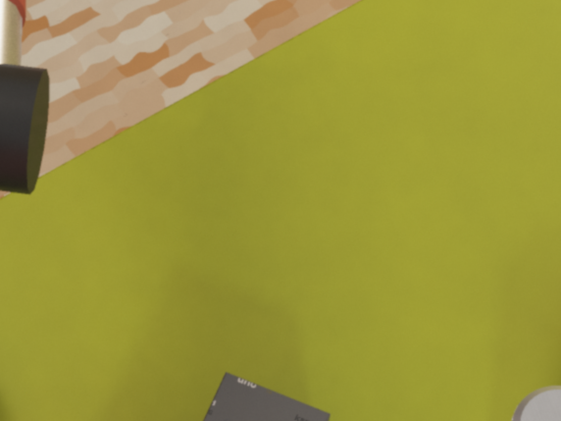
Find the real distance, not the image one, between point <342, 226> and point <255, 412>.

roughly 8 in

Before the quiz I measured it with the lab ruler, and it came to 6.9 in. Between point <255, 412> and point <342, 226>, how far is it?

6.9 in

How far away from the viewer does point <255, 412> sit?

roughly 40.2 in

